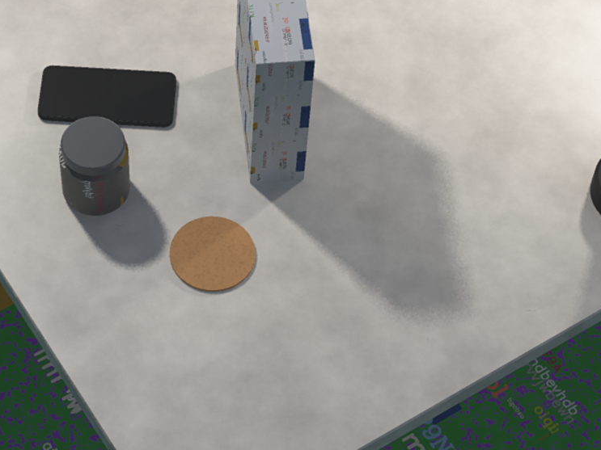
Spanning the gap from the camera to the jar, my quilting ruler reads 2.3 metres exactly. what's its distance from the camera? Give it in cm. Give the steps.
Depth: about 230.0 cm (from the question)
Answer: 230.0 cm
